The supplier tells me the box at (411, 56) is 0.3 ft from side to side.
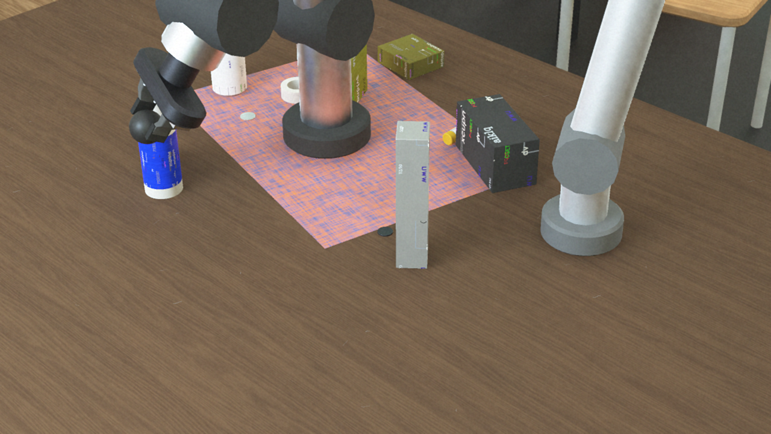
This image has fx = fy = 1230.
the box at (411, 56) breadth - 0.3 ft
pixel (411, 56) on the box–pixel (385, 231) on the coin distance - 1.5 ft
